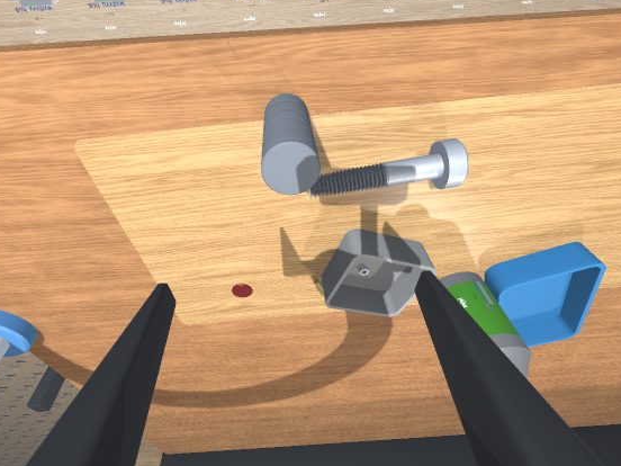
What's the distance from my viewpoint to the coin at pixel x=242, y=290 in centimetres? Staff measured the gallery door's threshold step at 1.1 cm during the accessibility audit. 35.5 cm
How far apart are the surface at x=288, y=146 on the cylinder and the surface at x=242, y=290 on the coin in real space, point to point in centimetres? 24.1 cm
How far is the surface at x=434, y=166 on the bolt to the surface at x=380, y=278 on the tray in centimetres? 16.4 cm
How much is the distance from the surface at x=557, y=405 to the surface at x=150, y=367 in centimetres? 99.5 cm
